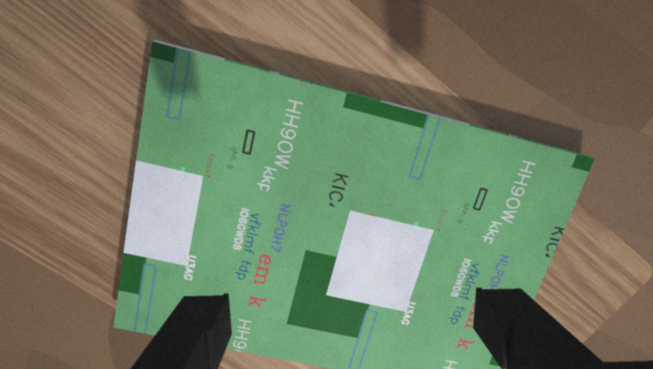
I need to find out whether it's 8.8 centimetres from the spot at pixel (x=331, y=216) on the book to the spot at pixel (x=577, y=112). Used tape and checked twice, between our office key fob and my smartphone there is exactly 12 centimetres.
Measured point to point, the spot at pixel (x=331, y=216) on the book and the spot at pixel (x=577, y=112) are 13.8 centimetres apart.
